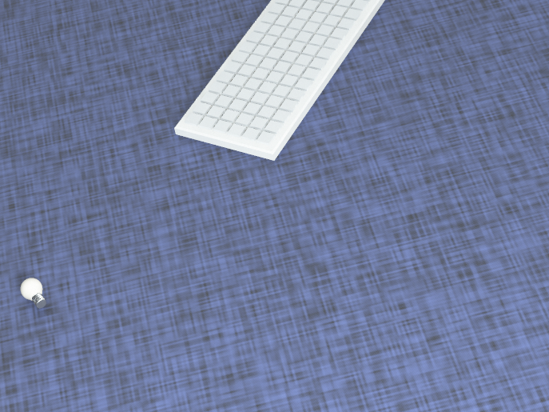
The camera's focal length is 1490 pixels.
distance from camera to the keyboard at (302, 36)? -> 1.8 m
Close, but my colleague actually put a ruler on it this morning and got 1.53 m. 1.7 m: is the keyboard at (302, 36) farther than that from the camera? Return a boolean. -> false
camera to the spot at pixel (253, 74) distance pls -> 1.5 m
